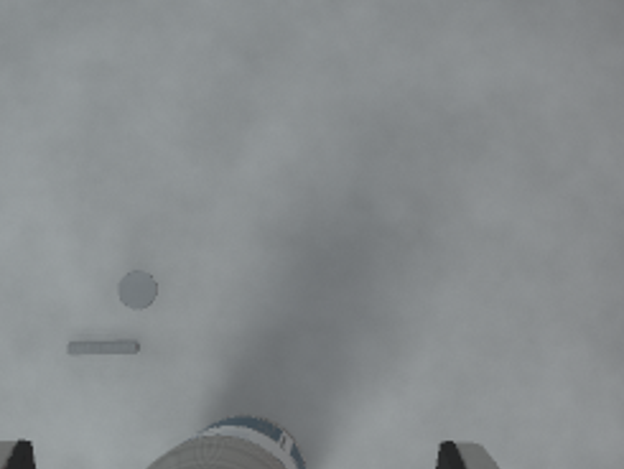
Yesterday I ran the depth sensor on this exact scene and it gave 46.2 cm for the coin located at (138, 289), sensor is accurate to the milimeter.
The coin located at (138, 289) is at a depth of 46.2 cm.
